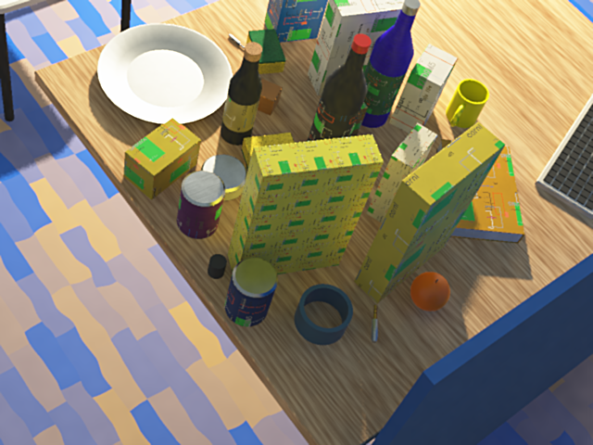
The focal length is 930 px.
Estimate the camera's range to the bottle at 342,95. 1.61 m
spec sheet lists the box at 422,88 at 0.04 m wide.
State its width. 0.04 m
